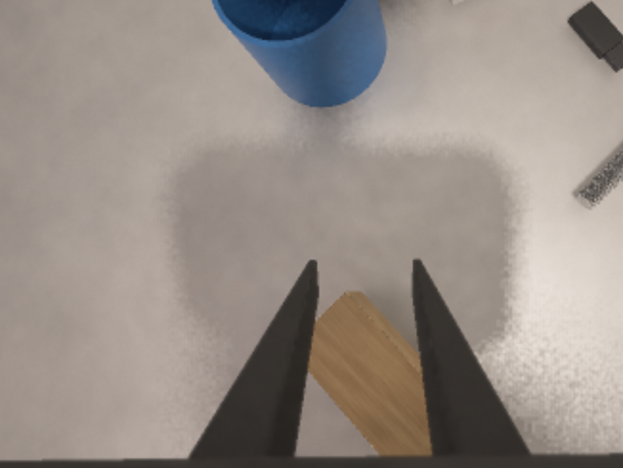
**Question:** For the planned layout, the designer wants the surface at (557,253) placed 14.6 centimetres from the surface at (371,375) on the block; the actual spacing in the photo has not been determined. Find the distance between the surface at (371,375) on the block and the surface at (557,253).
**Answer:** ~12.5 centimetres

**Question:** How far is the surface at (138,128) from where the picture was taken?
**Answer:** ~34.5 centimetres

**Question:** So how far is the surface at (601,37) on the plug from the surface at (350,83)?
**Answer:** ~14.4 centimetres

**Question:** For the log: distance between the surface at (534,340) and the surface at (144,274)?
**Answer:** ~24.6 centimetres

